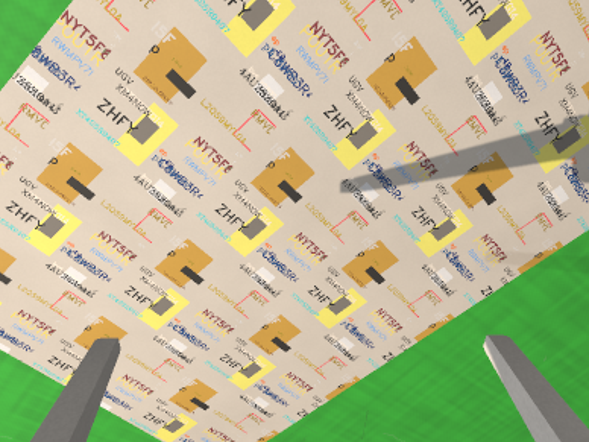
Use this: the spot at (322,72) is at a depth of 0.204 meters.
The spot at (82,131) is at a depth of 0.206 meters.
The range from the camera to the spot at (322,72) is 0.204 meters.
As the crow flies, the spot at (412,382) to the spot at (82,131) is 0.258 meters.
